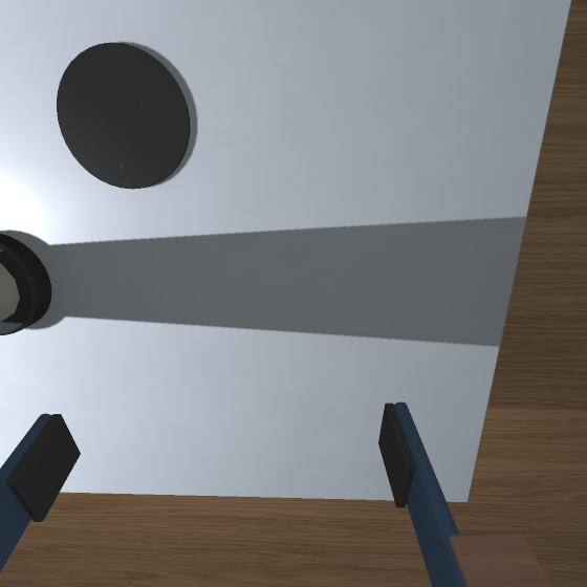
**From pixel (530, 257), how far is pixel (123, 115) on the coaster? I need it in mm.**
1123 mm

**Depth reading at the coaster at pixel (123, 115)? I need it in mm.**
264 mm

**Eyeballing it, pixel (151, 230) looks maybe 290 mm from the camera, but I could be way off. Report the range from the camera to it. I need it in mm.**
294 mm

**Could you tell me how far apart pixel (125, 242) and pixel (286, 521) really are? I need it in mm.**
1429 mm

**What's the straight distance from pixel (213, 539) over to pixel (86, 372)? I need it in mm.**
1414 mm

